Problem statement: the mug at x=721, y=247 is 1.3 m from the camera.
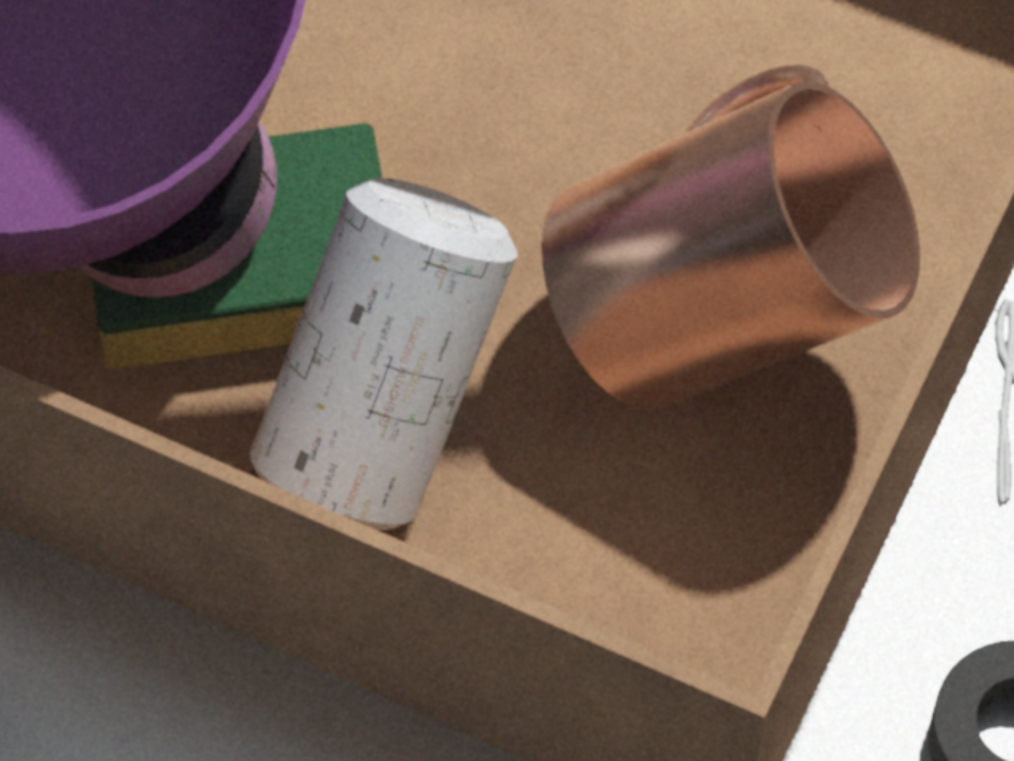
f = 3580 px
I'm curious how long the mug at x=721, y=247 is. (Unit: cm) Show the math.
Distance = 130.0 cm (given)
Endpoints: (551, 305), (896, 166)
Apparent size = √((896 - 551)² + (305 - 166)²) = 372 px
Actual size = distance × apparent size / focal length = 130.0 × 372 / 3580 = 13.5 cm
